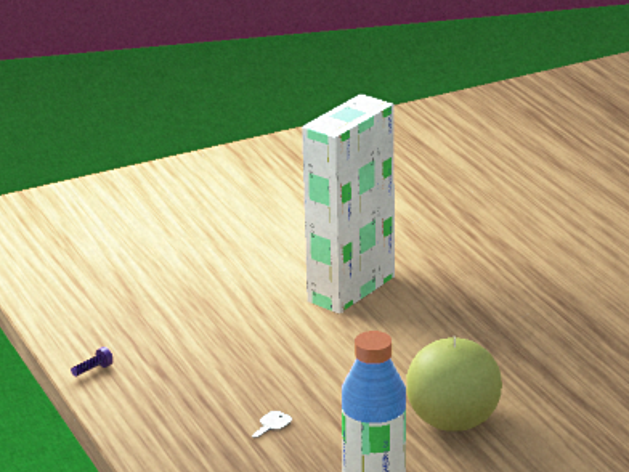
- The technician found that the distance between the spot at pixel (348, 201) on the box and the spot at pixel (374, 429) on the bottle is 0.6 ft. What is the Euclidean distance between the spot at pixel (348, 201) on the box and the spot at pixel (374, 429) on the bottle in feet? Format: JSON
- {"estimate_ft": 0.6}
